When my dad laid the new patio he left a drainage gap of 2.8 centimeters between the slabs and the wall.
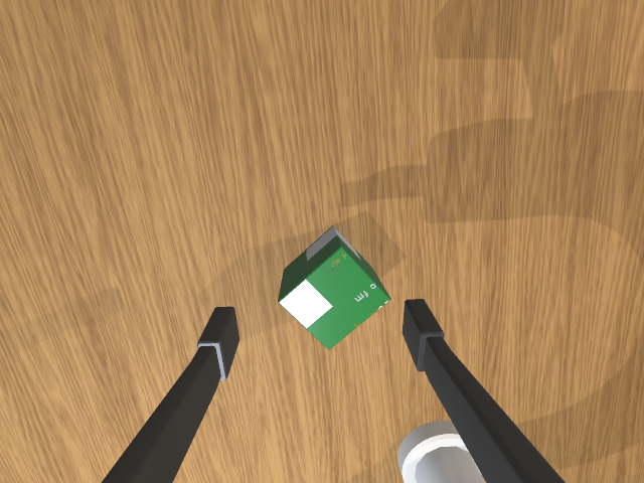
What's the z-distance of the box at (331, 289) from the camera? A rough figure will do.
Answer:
22 centimeters
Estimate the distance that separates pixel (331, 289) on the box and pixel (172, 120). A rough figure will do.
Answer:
18 centimeters
